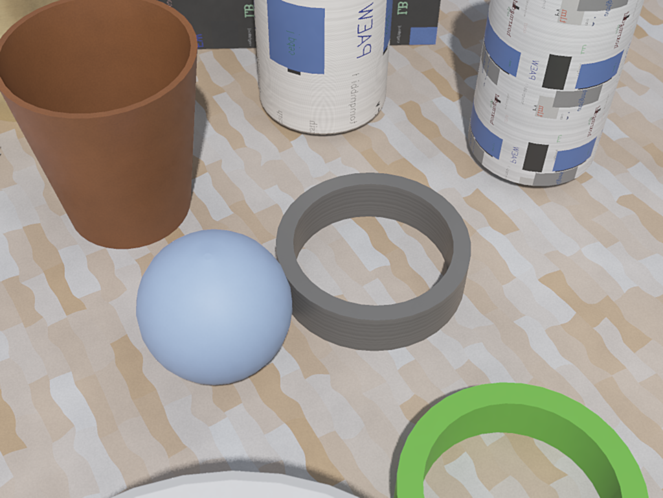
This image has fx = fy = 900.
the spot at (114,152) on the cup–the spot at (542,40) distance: 20 cm
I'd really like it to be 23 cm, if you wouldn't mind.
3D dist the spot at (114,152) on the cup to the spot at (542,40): 20 cm
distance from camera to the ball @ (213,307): 36 cm
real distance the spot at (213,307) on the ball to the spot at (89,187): 10 cm
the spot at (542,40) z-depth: 41 cm
